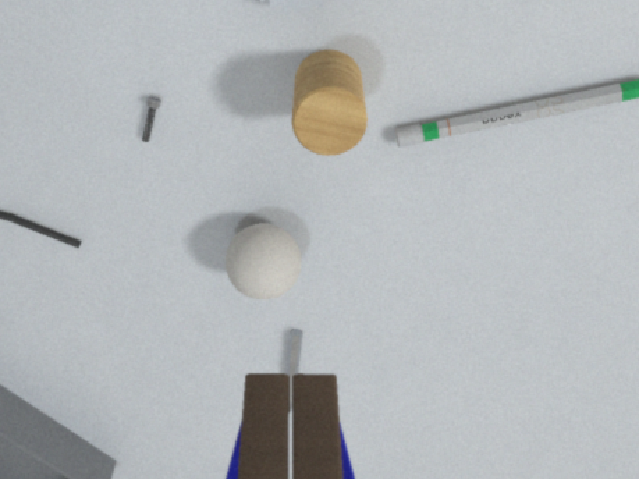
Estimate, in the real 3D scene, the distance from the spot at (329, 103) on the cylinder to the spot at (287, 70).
5.3 cm
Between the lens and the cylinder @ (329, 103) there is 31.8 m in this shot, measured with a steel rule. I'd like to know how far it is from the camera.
About 31.8 cm, going by the photo. Is 31.8 m a typo?
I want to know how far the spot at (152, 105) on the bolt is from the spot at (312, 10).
9.4 cm
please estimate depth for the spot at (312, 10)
34.3 cm
